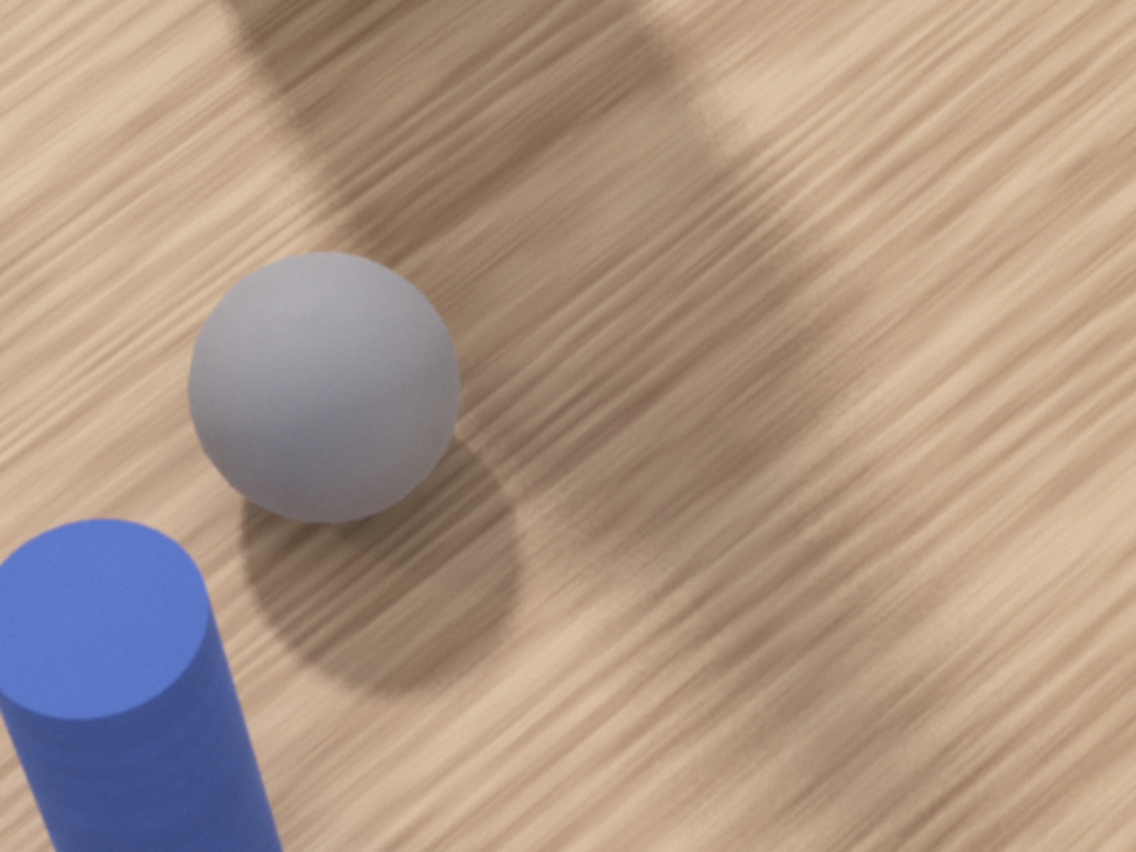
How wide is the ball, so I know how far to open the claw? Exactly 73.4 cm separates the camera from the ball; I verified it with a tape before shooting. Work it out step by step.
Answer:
Distance ≈ 73.4 cm, as given
Endpoints: (188, 387), (460, 387)
Size in the image = 460 - 188 = 272 px
Focal length ≈ 4000 px
Physical size = distance × size in the image / focal length = 73.4 × 272 / 4000 = 5.0 cm
